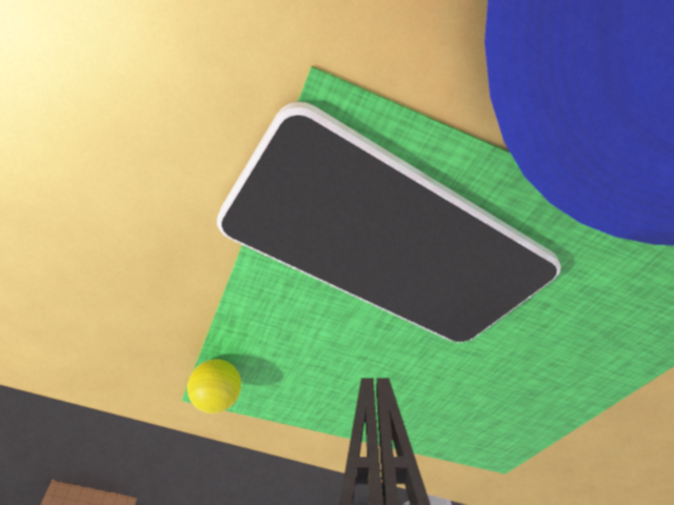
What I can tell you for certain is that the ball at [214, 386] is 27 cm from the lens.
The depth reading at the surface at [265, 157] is 19 cm.
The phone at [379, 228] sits 21 cm from the camera.
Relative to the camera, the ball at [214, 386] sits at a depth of 27 cm.
